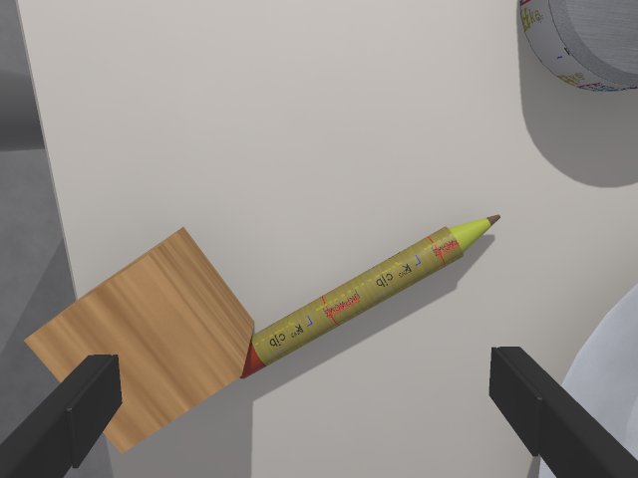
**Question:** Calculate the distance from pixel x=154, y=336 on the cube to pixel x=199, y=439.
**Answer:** Measured point to point, pixel x=154, y=336 on the cube and pixel x=199, y=439 are 3.9 inches apart.

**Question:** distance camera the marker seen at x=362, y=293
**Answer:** The marker seen at x=362, y=293 has a depth from the camera of 9.4 inches.

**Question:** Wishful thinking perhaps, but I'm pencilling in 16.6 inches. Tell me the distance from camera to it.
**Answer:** The z-distance from the camera to the marker seen at x=362, y=293 is 9.4 inches.

